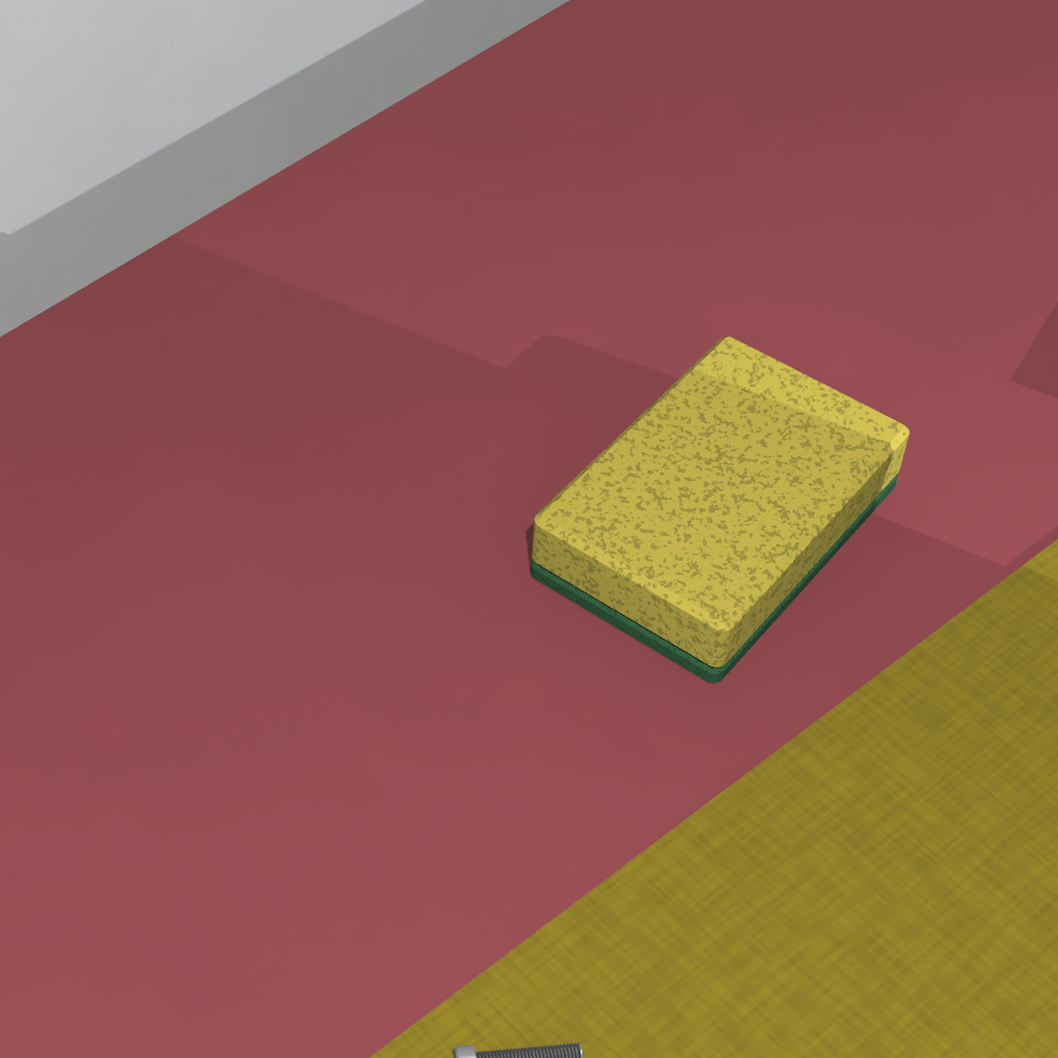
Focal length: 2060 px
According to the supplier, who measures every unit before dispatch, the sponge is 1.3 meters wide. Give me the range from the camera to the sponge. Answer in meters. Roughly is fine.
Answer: It's about 0.58 meters away.
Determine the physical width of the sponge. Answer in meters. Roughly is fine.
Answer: 1.3 meters can't be right. It looks like about 0.07 meters.
